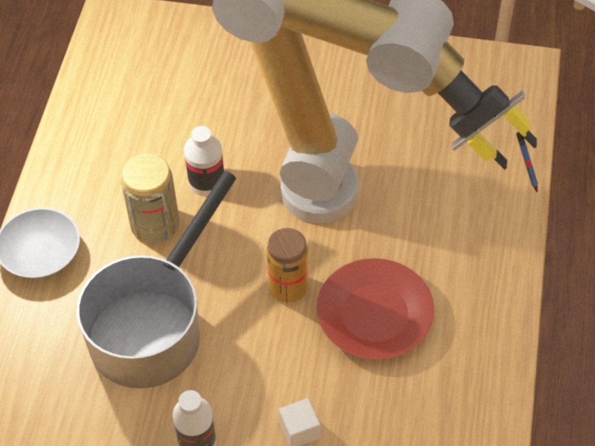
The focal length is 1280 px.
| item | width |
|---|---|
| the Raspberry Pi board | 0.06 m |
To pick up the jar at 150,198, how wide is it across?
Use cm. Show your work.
Depth ≈ 192.2 cm
Opposite edges: (125, 203), (174, 193)
Size in pixels = √((174 - 125)² + (203 - 193)²) = 50 px
Real size = depth · size in pixels / focal length = 192.2 · 50 / 1280 = 7.5 cm
